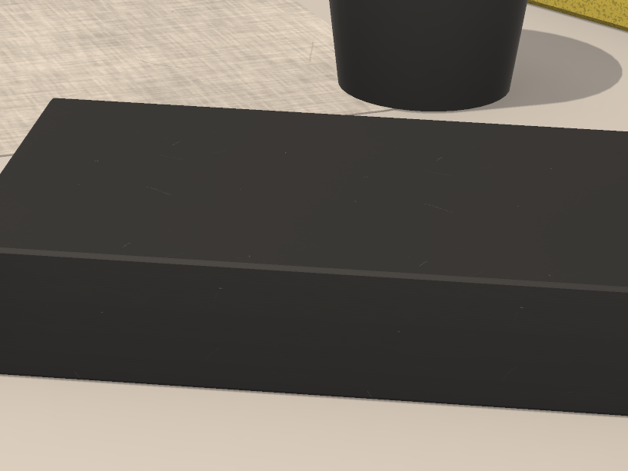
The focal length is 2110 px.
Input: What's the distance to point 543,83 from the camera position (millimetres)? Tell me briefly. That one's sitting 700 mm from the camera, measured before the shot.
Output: The range from the camera to point 543,83 is 700 mm.
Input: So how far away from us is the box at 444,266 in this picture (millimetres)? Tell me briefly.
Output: Relative to the camera, the box at 444,266 sits at a depth of 477 mm.
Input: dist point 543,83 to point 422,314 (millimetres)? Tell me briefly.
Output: The segment joining point 543,83 and point 422,314 has a length of 241 mm.
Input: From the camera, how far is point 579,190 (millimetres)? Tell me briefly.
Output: Along the camera's viewing axis, point 579,190 is 522 mm out.
